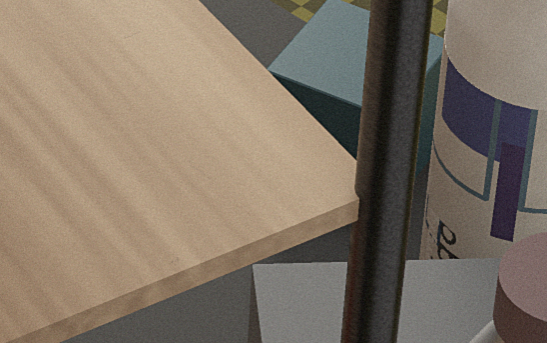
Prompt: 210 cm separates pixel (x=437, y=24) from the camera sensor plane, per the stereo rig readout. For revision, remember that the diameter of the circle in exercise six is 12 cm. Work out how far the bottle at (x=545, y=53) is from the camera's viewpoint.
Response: 76 cm

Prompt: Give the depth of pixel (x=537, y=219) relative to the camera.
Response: 80 cm

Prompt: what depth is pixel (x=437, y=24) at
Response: 210 cm

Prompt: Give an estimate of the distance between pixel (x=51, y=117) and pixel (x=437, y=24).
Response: 154 cm

